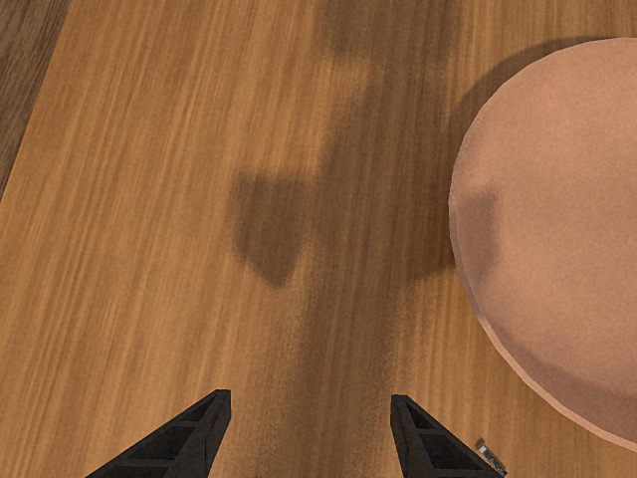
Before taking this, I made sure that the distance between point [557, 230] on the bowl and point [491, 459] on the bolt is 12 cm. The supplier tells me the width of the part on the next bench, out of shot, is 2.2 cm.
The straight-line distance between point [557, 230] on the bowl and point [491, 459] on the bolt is 12 cm.
